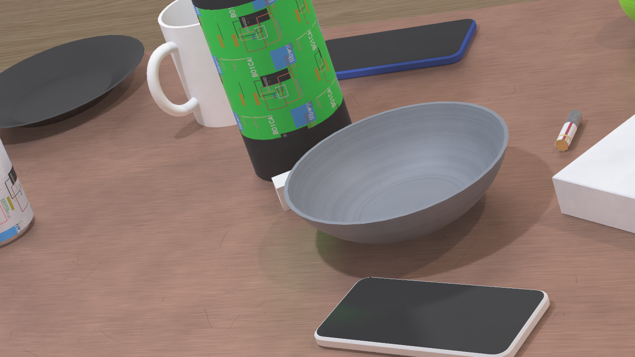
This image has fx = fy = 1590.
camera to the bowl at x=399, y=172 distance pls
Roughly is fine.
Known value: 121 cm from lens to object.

121 cm.

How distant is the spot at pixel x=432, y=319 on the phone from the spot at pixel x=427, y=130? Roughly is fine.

Straight line: 23 cm.

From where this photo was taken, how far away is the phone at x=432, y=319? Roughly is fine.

It's 102 cm away.

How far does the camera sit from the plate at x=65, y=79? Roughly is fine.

The depth is 161 cm.

